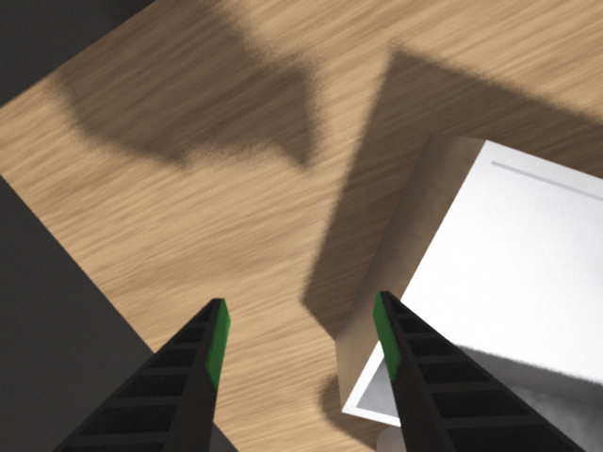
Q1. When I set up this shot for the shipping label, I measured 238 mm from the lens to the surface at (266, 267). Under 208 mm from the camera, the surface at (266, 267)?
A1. No.

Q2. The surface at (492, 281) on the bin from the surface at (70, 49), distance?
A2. 1355 mm.

